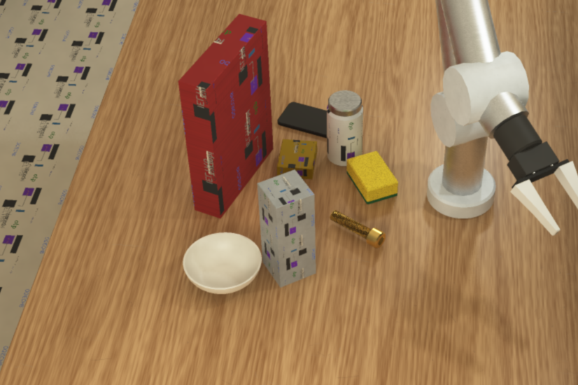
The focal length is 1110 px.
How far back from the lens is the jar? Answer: 198 cm
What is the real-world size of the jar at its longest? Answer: 14 cm
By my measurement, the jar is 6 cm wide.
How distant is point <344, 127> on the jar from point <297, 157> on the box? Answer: 11 cm
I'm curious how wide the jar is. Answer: 6 cm
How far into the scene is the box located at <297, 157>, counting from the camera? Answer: 194 cm
